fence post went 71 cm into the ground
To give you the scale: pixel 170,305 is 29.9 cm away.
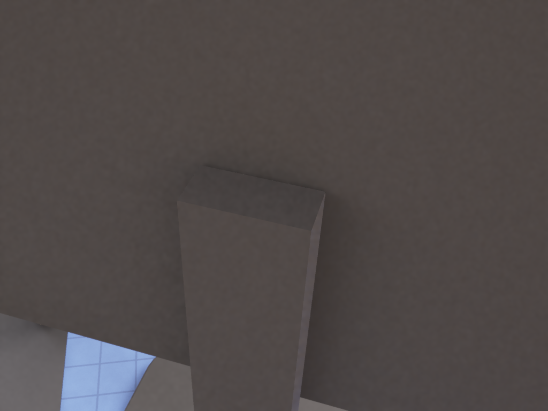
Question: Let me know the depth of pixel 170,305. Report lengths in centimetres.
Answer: 29.9 cm.

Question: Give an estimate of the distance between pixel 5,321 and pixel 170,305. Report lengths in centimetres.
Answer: 25.2 cm.

